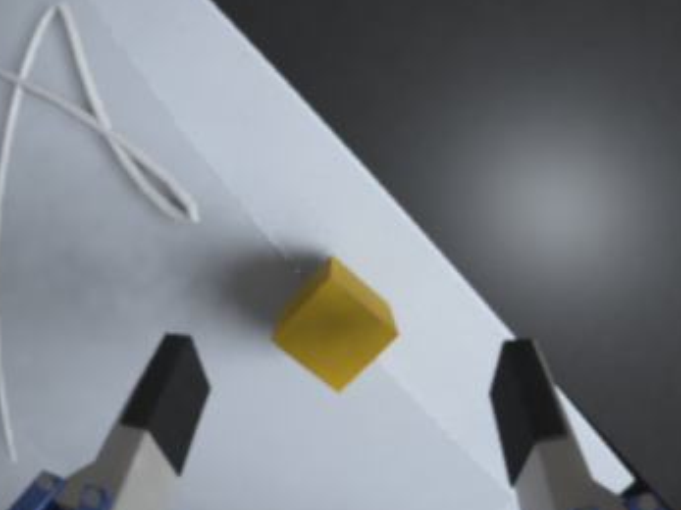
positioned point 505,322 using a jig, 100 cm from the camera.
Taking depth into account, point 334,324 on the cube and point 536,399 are 7 cm apart.
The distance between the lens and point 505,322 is 100 cm.
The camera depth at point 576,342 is 102 cm.
